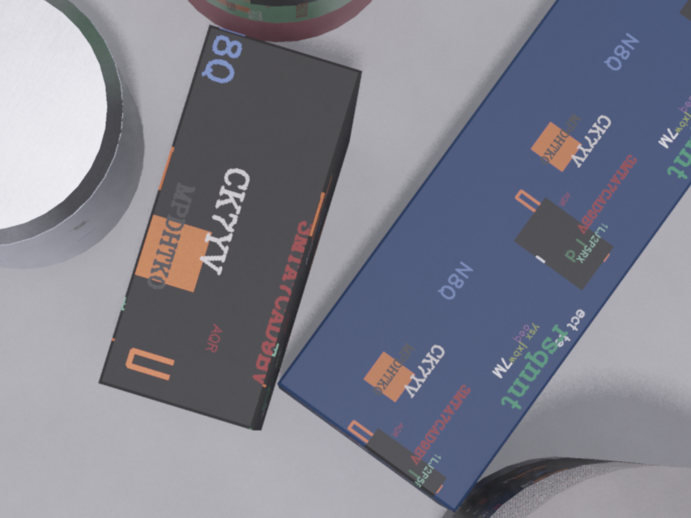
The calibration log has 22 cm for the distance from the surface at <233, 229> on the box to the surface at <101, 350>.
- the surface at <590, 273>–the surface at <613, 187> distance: 3.1 cm
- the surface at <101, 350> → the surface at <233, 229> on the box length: 22 cm
